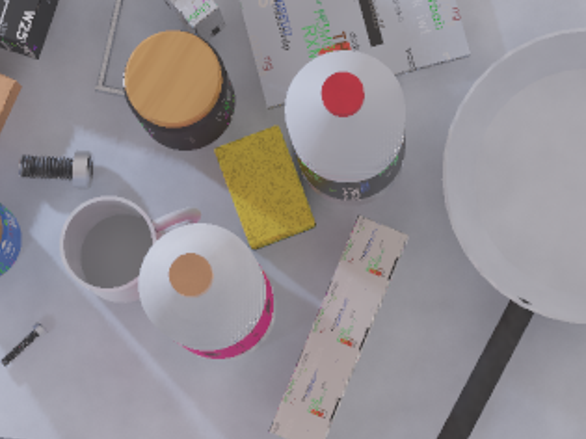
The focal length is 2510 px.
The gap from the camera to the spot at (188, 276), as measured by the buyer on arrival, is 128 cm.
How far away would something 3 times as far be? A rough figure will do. 384 cm
